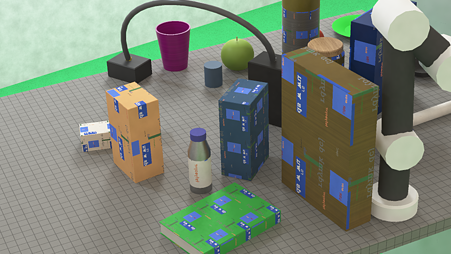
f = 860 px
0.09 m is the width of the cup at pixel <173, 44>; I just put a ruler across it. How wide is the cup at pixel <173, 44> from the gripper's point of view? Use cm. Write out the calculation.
Real size ≈ 9.0 cm (as stated)
So the width is 9.0 cm.
